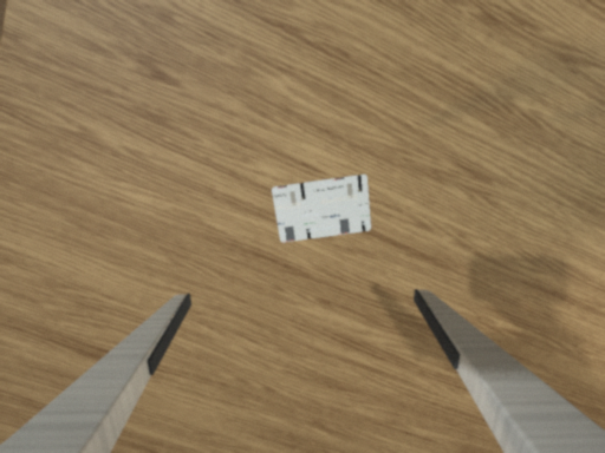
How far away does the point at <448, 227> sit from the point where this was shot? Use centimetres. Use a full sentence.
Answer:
The range from the camera to the point at <448, 227> is 32.7 cm.
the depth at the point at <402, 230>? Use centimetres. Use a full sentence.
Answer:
The distance between the lens and the point at <402, 230> is 32.8 cm.
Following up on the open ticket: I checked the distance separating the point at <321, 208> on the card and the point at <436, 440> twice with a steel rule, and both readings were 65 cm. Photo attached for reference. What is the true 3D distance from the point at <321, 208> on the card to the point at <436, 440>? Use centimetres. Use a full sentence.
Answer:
The direct distance between the point at <321, 208> on the card and the point at <436, 440> works out to 65 cm.
